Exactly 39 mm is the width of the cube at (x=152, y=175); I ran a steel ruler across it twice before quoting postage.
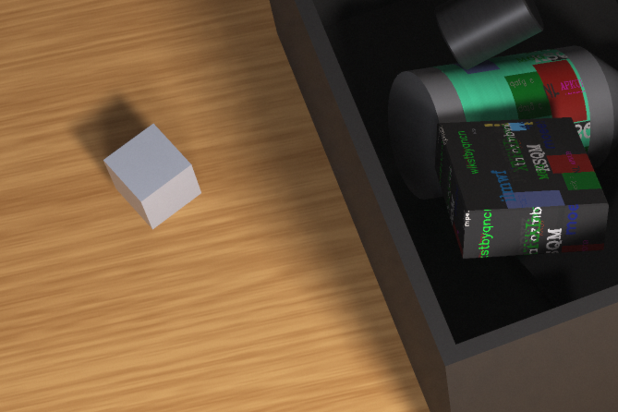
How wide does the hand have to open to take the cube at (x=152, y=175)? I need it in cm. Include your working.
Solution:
Physical size = 3.9 cm (given)
So the width is 3.9 cm.
